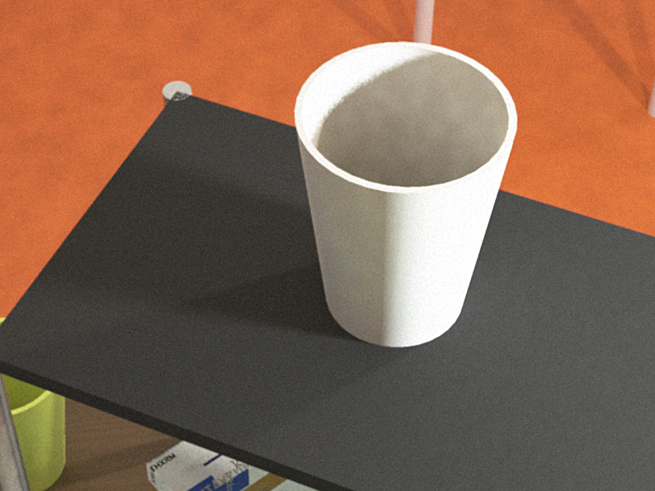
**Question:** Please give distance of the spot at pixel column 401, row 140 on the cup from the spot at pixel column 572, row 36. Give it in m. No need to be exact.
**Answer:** 1.87 meters.

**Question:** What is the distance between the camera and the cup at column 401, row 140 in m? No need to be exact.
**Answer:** 0.65 meters.

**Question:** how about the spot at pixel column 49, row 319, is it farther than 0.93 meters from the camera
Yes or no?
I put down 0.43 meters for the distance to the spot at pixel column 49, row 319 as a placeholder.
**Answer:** No.

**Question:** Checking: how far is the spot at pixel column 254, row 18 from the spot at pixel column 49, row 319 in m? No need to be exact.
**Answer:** 1.87 meters.

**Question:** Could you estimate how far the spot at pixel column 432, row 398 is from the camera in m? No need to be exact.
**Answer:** 0.64 meters.

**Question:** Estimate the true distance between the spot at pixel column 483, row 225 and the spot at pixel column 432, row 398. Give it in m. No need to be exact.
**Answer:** 0.08 meters.

